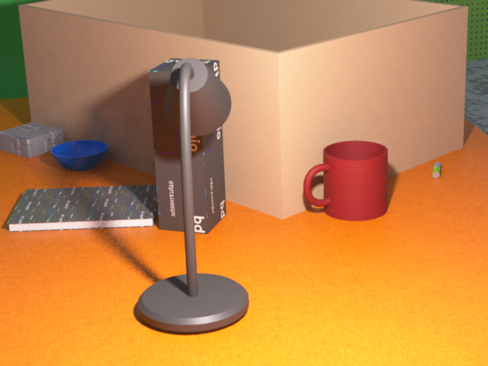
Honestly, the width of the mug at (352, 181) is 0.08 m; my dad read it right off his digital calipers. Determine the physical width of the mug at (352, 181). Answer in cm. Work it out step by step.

Physical size ≈ 8.0 cm (given)
There's nothing to calculate: the width is 8.0 cm.
